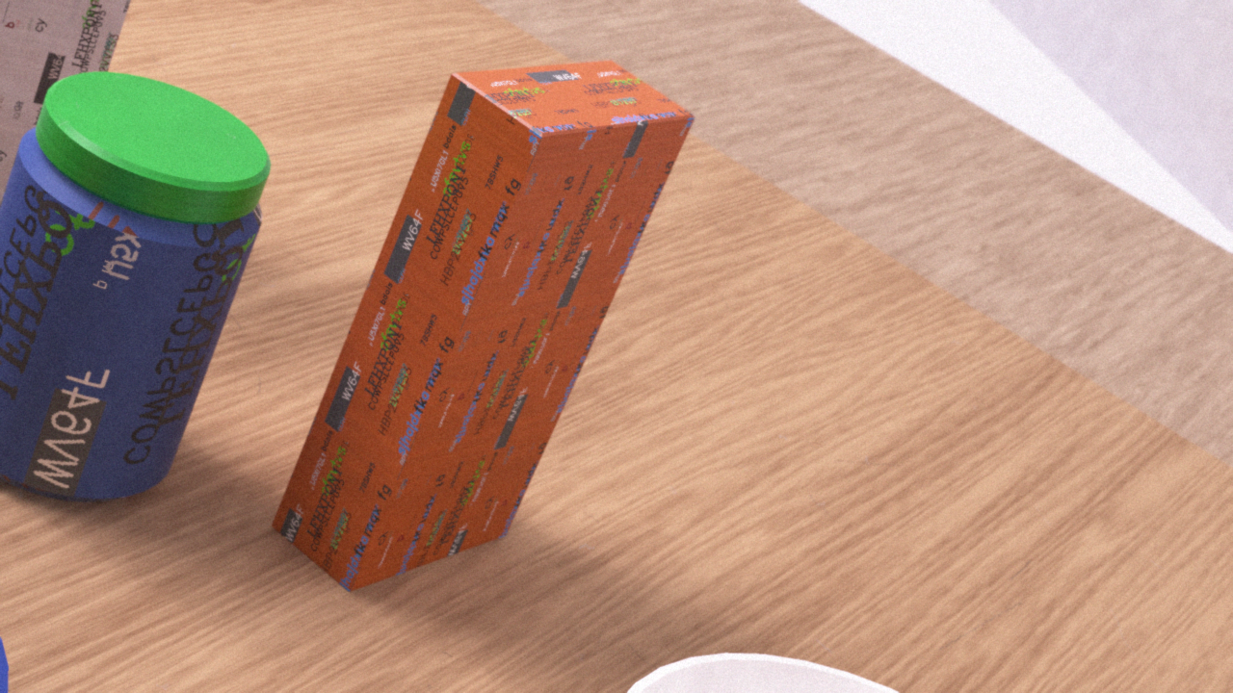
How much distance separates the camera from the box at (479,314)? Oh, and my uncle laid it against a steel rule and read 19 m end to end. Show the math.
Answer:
19 m can't be right, so I'll go by the picture.
Physical span ≈ 18.8 cm
Endpoints: (348, 591), (588, 62)
Span in pixels = √((588 - 348)² + (591 - 62)²) = 581 px
Focal length ≈ 2280 px
Distance = focal length × physical span / span in pixels = 2280 × 18.8 / 581 = 73.8 cm
